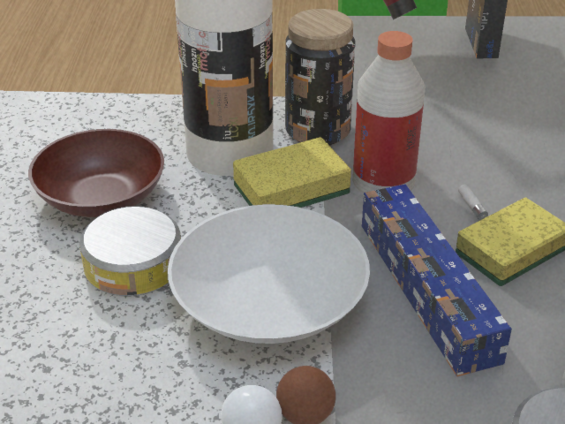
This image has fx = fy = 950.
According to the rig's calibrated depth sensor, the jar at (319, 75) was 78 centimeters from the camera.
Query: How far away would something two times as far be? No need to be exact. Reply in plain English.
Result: That comes to 156 centimeters.
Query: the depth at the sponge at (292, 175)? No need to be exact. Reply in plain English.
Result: That's 75 centimeters.
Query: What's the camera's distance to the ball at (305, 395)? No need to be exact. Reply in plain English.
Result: 56 centimeters from the camera.
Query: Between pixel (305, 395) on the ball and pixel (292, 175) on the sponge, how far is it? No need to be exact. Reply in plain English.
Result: Straight line: 23 centimeters.
